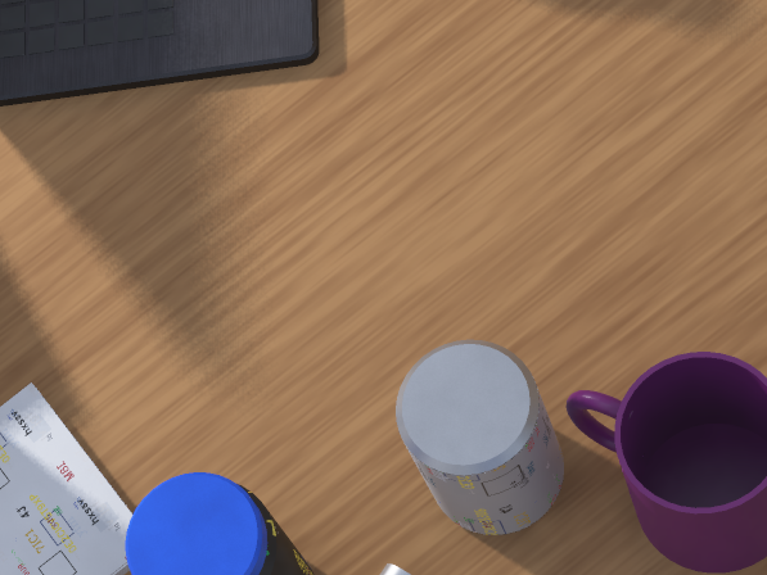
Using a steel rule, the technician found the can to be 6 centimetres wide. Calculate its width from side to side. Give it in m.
0.06 m
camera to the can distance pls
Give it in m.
1.07 m
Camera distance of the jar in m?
1.06 m
